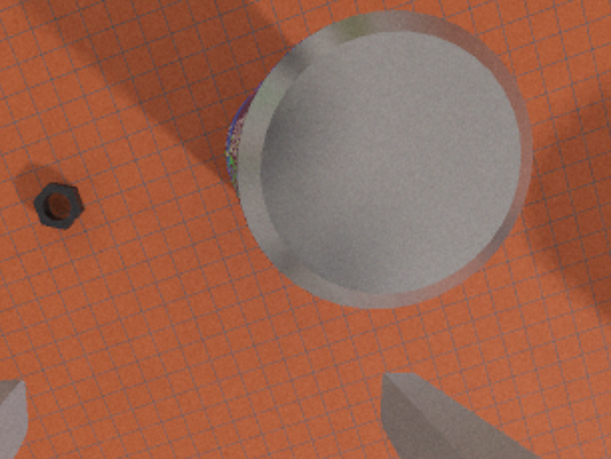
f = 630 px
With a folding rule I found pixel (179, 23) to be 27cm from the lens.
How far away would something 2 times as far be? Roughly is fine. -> 54cm
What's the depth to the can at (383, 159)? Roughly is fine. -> 13cm
